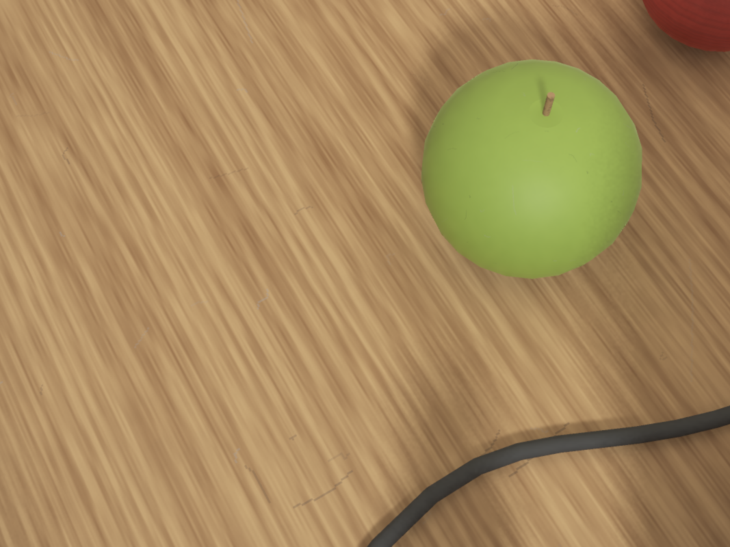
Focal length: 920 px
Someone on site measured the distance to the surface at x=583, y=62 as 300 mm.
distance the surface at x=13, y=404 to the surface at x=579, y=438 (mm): 154
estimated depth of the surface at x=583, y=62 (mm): 300
